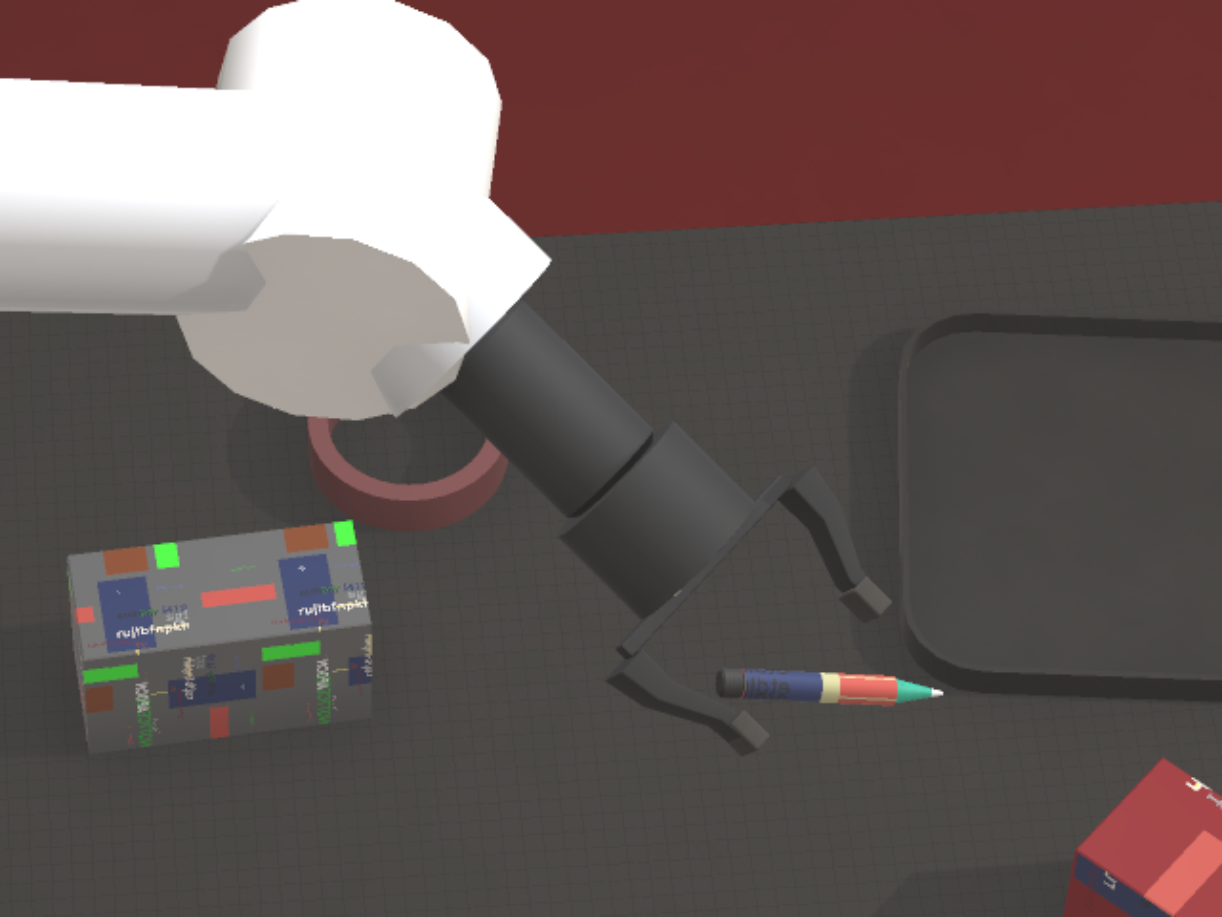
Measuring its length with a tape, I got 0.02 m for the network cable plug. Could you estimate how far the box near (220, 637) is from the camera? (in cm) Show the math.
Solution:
True size ≈ 13.2 cm
Edge pixels: (74, 655), (370, 617)
Apparent size = √((370 - 74)² + (655 - 617)²) = 298 px
Focal length ≈ 5530 px
Depth = focal length × true size / apparent size = 5530 × 13.2 / 298 = 245.0 cm
